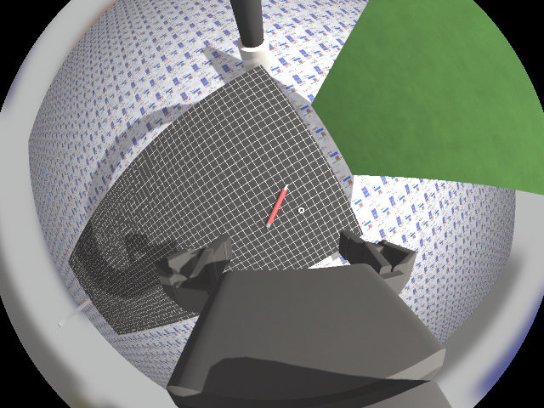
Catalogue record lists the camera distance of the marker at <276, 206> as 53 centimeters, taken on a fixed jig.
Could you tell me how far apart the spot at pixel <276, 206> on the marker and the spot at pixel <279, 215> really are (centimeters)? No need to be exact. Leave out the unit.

4

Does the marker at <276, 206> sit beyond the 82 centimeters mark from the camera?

no

